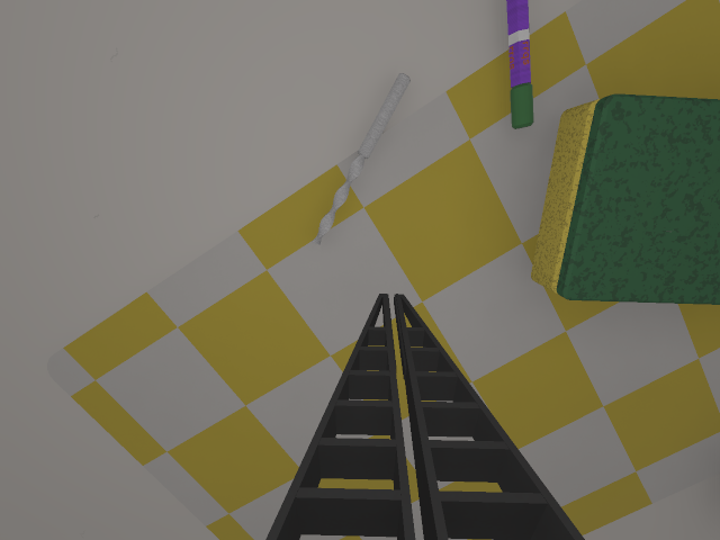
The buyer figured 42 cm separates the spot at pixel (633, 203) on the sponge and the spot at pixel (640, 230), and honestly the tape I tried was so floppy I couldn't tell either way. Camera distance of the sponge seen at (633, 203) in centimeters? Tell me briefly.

Close to 11.4 cm.

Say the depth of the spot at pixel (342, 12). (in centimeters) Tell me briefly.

About 11.9 cm from the camera.

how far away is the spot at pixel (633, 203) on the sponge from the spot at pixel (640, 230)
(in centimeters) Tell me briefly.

About 1.1 cm apart.

